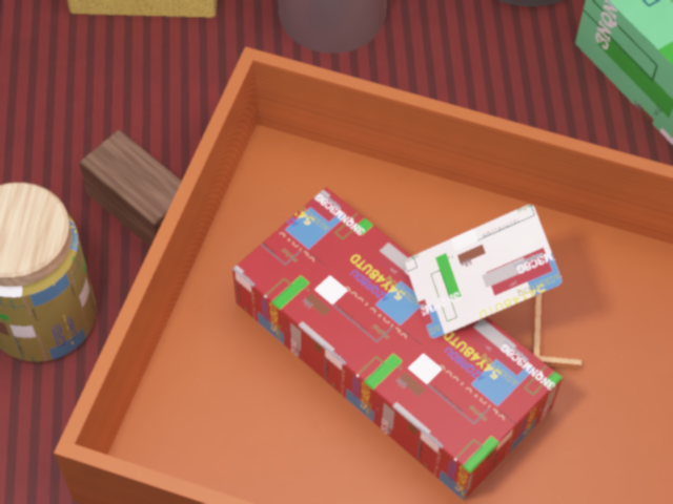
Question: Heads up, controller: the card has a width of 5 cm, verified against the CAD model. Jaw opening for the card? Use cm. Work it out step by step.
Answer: Real size ≈ 5.0 cm (from the question)
So the width is 5.0 cm.
